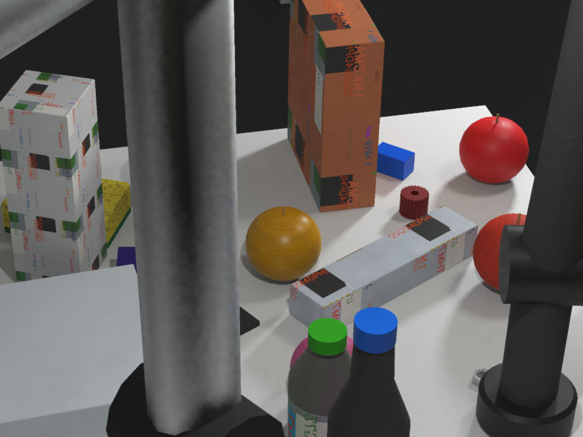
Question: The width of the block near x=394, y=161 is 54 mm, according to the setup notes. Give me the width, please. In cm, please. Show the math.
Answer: Physical size = 5.4 cm (as stated)
Answer: 5.4 cm
